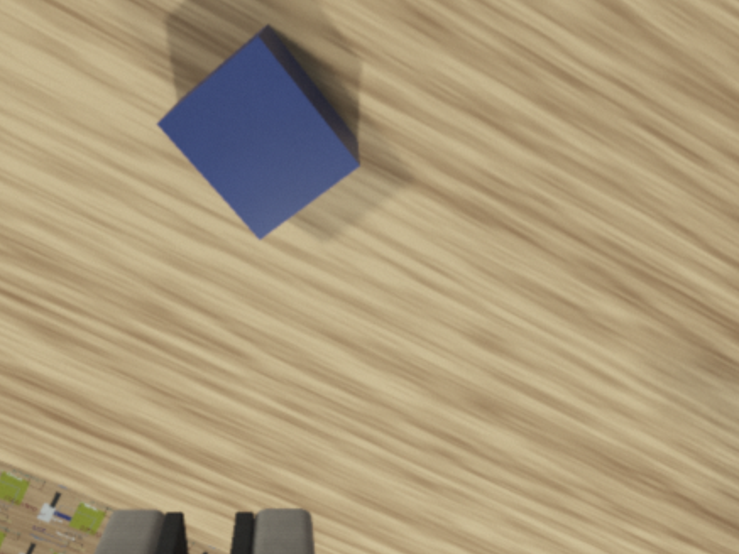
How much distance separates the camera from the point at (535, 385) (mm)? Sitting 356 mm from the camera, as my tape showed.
356 millimetres
